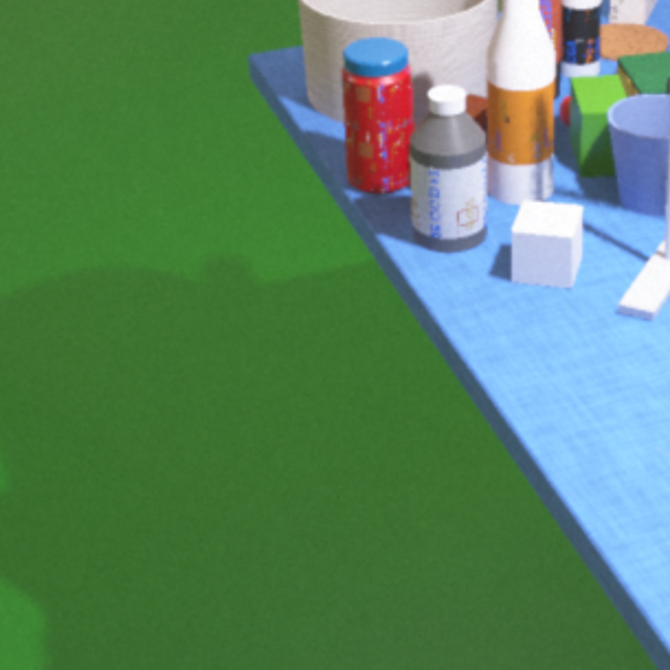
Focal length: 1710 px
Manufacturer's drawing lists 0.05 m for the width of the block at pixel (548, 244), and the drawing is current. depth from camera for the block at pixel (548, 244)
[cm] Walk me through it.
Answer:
True size ≈ 5.0 cm, as given
Endpoints: (512, 244), (581, 244)
Size in pixels = 581 - 512 = 69 px
Depth = focal length * true size / size in pixels = 1710 * 5.0 / 69 = 123.9 cm
